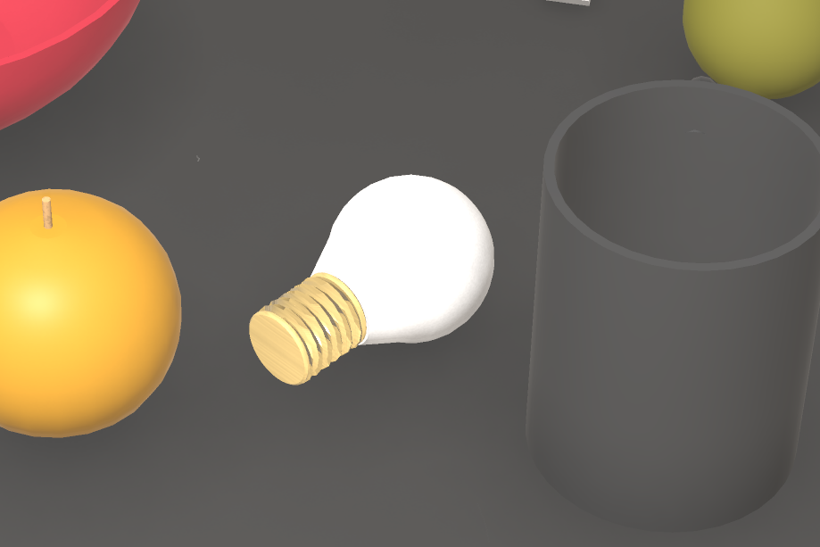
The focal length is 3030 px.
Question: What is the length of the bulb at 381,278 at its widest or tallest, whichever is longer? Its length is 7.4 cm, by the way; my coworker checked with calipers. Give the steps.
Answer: True size = 7.4 cm (given)
There's nothing to calculate: the length is 7.4 cm.
